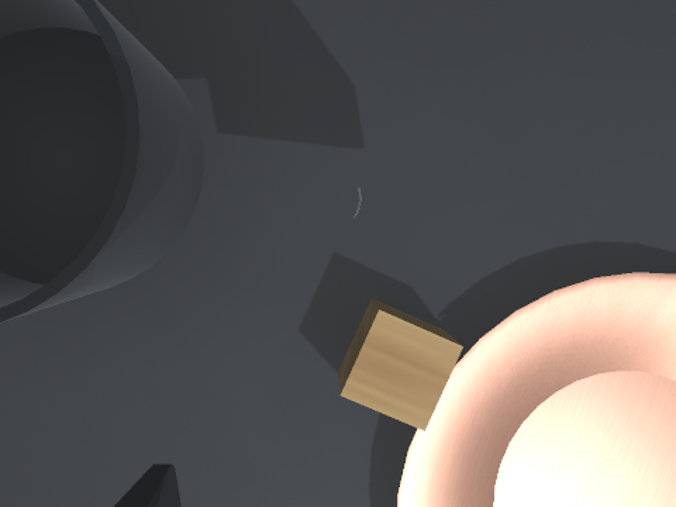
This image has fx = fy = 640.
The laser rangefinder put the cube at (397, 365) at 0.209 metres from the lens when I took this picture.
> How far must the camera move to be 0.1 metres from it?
0.109 metres
